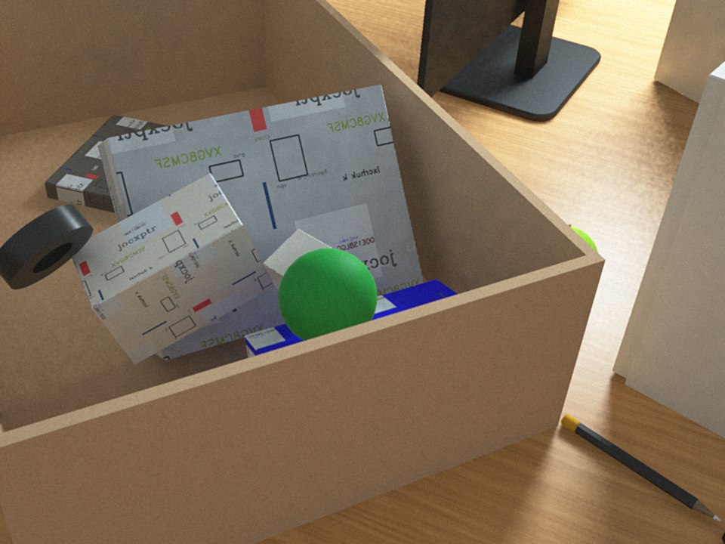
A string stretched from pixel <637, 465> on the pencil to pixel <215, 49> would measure 662 mm.
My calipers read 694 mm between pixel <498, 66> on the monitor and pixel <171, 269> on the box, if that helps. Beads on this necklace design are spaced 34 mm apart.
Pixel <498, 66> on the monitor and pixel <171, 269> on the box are 694 mm apart.
